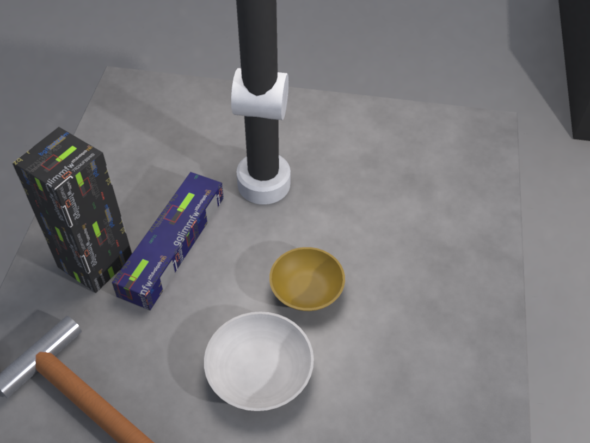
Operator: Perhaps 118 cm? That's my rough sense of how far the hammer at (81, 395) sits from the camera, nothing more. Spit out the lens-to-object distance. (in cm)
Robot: Estimated at 81 cm.
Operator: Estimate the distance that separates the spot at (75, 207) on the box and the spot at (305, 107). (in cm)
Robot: My estimate is 45 cm.
